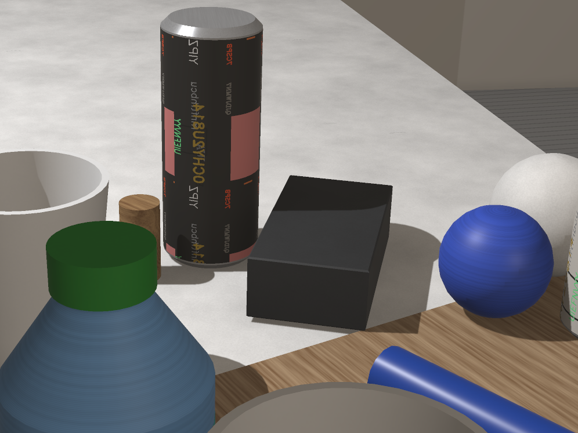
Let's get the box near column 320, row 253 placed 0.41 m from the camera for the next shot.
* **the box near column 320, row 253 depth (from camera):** 0.54 m
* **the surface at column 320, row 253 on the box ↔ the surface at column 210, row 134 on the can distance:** 0.09 m
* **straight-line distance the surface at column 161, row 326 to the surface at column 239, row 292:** 0.27 m
